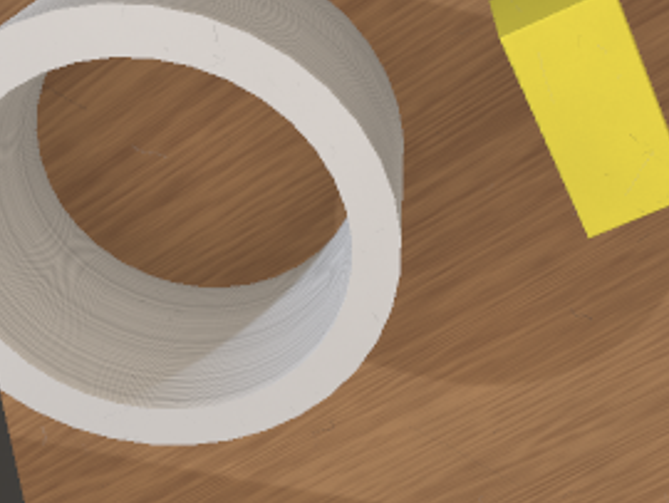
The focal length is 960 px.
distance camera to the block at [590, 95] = 7.2 inches
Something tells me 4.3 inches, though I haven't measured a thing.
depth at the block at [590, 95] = 7.2 inches
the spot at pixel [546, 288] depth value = 9.5 inches
